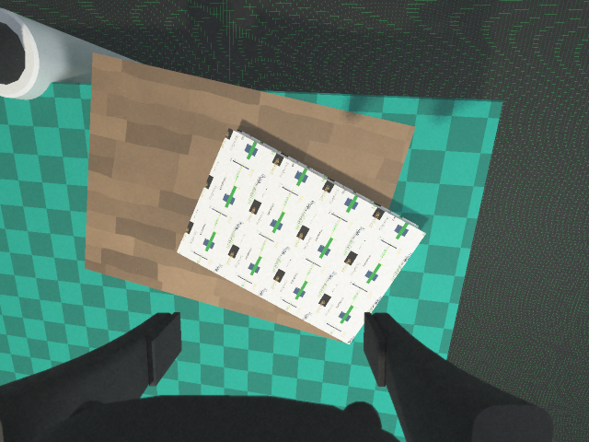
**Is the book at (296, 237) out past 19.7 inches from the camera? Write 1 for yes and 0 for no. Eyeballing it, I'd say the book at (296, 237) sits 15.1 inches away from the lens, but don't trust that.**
0

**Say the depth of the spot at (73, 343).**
17.7 inches

